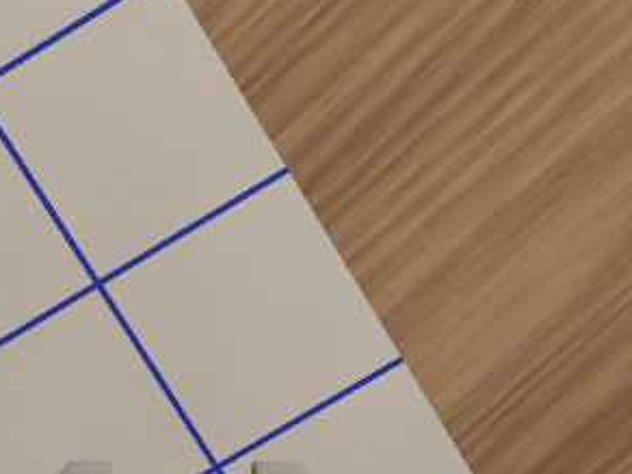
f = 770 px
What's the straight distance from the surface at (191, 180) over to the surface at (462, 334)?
0.065 m
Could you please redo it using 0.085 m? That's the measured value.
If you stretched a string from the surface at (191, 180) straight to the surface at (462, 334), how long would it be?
0.085 m
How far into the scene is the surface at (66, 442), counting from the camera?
0.21 m
